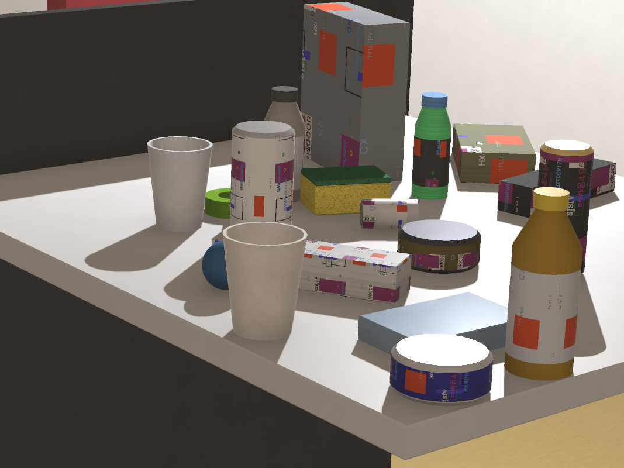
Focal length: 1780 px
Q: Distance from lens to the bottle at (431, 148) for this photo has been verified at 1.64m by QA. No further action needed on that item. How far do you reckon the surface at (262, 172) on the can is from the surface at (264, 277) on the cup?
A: Straight line: 0.24m.
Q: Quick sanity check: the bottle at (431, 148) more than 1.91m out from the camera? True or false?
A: False.
